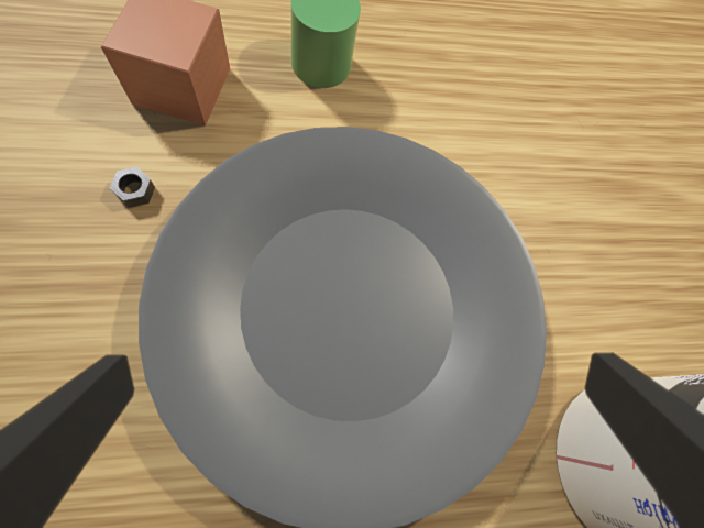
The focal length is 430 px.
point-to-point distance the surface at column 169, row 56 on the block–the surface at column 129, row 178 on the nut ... 2.4 inches
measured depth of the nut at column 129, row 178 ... 8.2 inches
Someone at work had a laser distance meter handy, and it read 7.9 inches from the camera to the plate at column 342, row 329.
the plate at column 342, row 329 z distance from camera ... 7.9 inches
